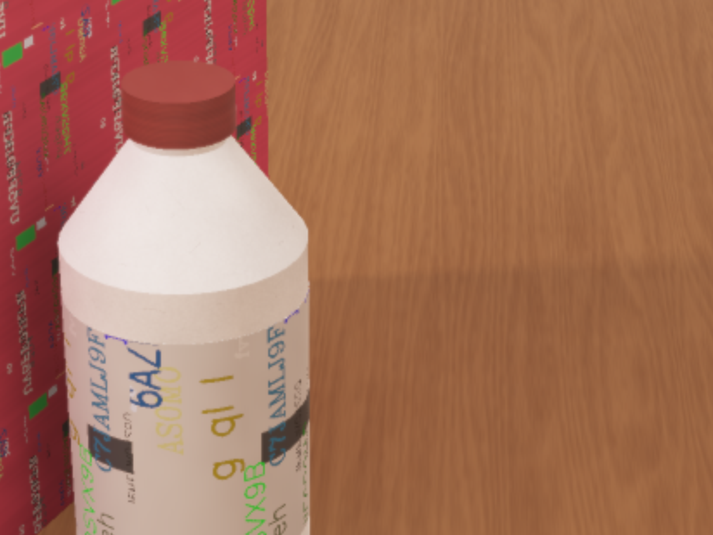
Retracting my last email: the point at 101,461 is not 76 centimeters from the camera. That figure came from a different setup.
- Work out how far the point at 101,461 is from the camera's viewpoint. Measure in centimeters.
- 59 centimeters
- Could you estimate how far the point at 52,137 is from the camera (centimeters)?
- 60 centimeters
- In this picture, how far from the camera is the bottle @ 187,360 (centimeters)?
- 56 centimeters
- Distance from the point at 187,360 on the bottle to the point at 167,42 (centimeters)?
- 13 centimeters
